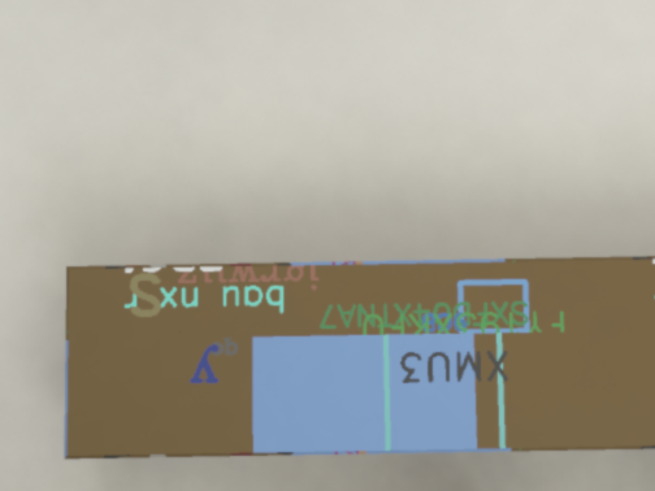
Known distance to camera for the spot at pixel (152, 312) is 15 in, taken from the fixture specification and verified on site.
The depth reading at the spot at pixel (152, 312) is 15 in.
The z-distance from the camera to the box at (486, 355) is 14.9 in.
